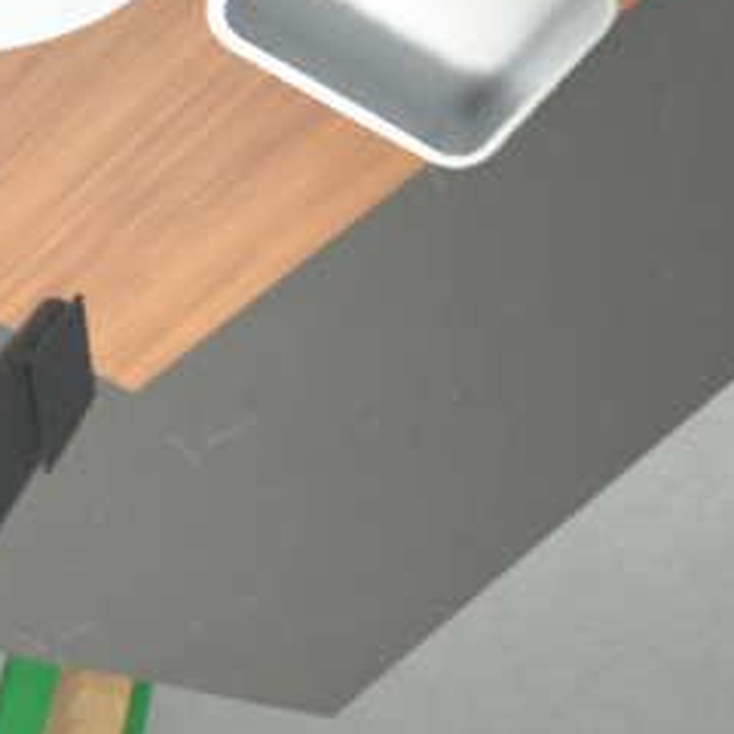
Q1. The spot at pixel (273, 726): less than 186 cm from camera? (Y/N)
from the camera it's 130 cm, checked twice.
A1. Y.

